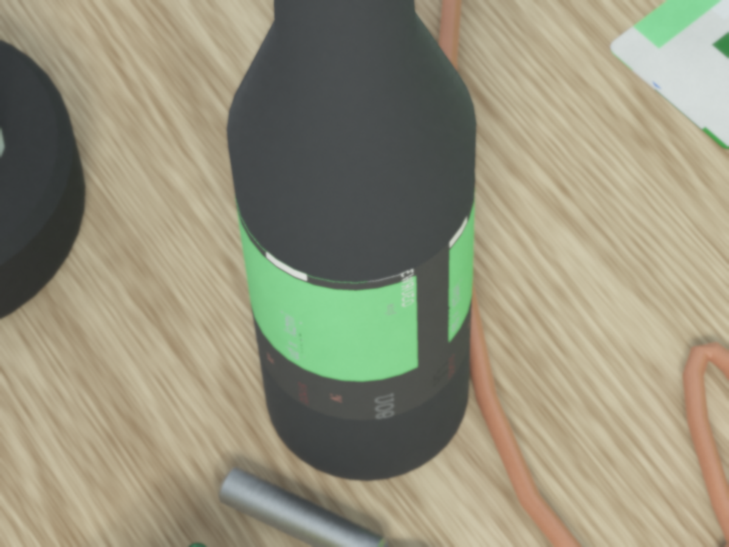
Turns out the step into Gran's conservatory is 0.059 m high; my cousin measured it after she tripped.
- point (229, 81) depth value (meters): 0.703
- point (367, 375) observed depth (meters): 0.576
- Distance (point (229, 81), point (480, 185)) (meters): 0.089
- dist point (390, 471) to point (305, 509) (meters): 0.029
